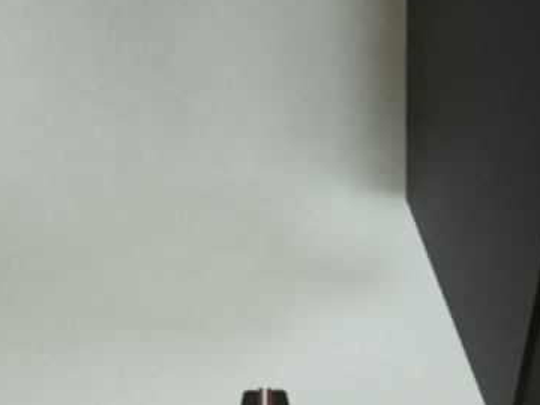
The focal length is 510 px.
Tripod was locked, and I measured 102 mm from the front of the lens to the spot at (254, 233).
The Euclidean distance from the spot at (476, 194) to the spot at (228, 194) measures 51 mm.
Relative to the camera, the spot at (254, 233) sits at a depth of 102 mm.
